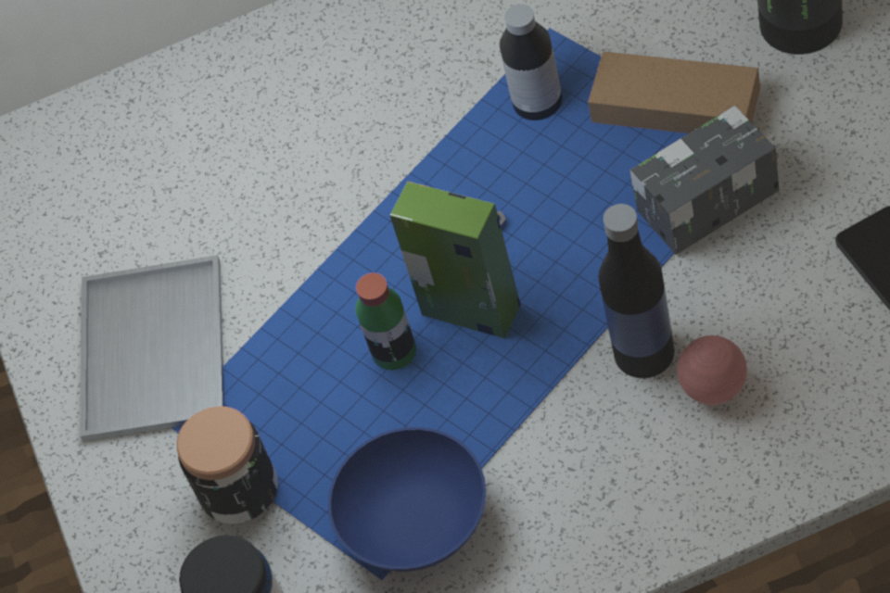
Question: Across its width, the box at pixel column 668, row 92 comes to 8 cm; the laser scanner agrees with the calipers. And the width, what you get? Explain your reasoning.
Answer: Real size ≈ 8.0 cm, as given
So the width is 8.0 cm.
